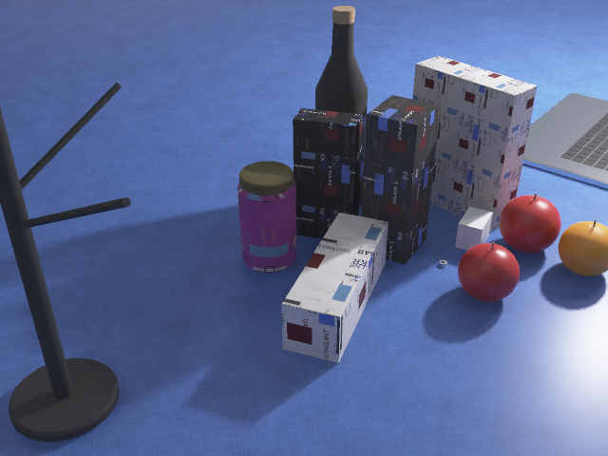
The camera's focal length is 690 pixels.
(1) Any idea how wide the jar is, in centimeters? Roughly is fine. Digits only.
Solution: 7
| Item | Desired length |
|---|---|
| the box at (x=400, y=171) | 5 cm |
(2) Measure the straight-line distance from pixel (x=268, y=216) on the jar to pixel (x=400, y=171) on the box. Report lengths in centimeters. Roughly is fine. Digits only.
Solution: 18
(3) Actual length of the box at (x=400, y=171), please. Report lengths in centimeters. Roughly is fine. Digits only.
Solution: 22
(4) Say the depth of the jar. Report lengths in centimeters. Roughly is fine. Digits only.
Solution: 89
